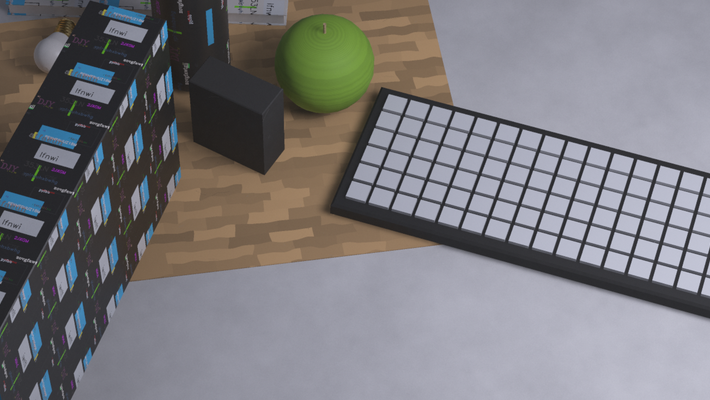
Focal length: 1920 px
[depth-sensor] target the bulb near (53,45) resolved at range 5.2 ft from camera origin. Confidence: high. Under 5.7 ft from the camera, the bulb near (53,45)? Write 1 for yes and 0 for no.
1
